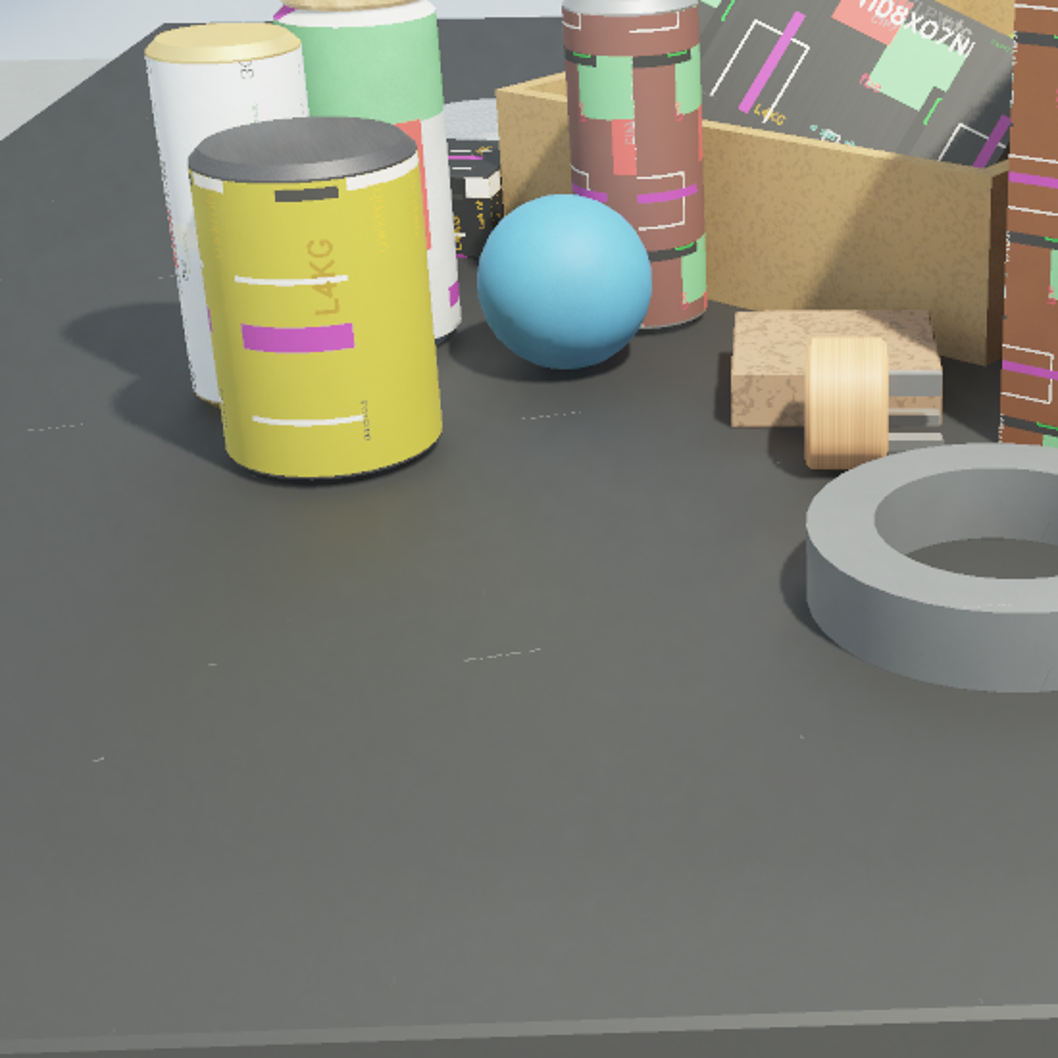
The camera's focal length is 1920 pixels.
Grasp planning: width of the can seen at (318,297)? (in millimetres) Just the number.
71
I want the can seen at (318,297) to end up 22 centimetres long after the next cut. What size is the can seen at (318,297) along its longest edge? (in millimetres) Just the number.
122
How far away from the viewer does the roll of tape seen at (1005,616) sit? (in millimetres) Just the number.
506
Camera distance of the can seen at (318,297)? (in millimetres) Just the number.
616
